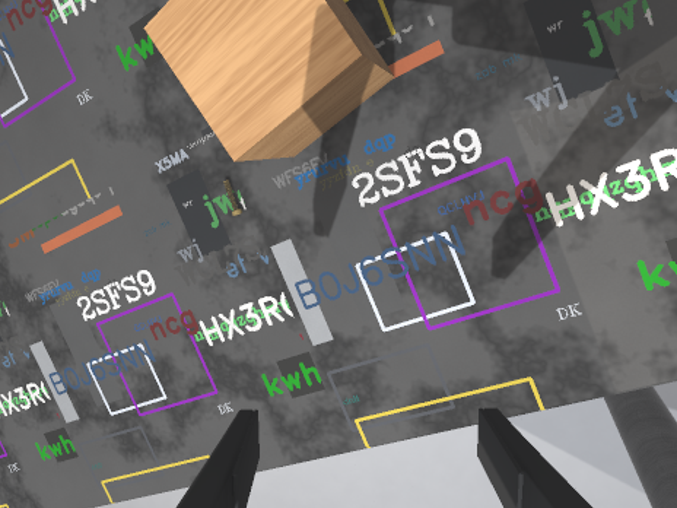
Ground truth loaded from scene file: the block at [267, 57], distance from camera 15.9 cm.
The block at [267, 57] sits 15.9 cm from the camera.
